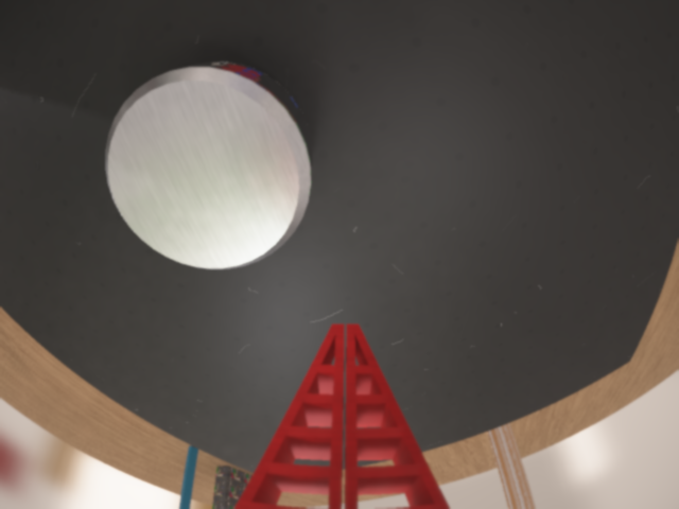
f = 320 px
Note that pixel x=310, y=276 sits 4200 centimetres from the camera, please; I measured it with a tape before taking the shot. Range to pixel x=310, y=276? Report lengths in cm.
Roughly 18.2 centimetres. The 4200 centimetres figure must have the wrong number or unit.
